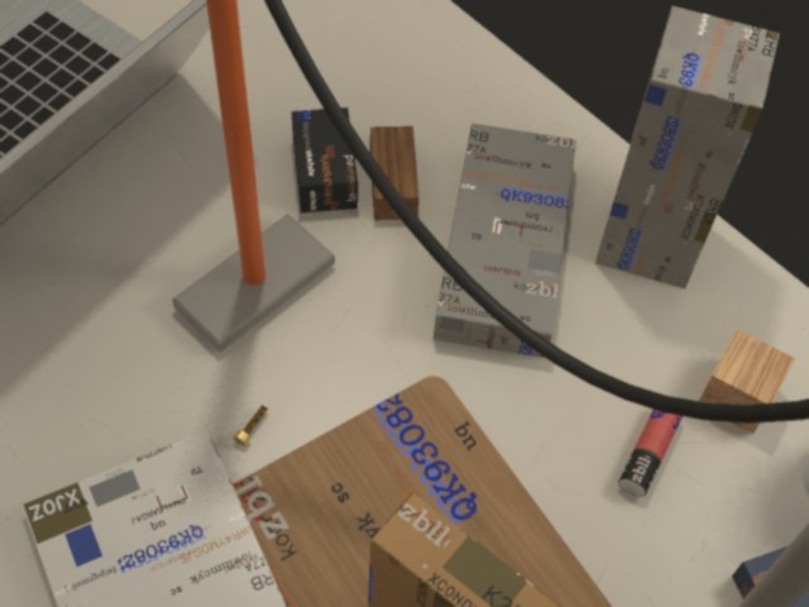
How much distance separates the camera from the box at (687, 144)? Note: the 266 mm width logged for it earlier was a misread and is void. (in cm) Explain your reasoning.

Physical size: about 7.2 cm
Opposite edges: (635, 132), (739, 164)
Size in pixels = sqrt((739 - 635)^2 + (164 - 132)^2) = 109 px
Focal length: about 1240 px
Depth = focal length * physical size / size in pixels = 1240 * 7.2 / 109 = 81.9 cm
